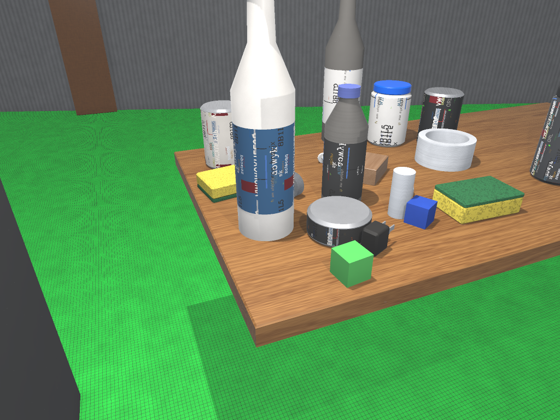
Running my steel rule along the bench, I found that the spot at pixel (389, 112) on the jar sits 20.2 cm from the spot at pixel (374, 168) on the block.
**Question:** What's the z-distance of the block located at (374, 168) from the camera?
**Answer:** Approx. 71.8 cm

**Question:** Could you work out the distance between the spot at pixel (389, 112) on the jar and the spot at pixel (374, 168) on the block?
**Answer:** 20.2 cm

